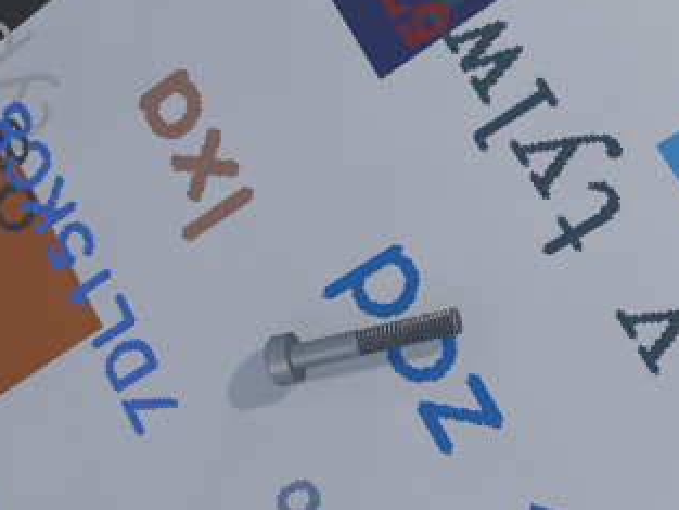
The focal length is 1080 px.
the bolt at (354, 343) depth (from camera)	23.2 centimeters
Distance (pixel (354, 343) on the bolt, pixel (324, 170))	4 centimeters
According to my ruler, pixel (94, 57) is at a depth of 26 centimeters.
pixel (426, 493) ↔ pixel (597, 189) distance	7.4 centimeters
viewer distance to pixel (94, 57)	26 centimeters
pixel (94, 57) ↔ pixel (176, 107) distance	2.6 centimeters
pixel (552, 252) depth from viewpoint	22.4 centimeters
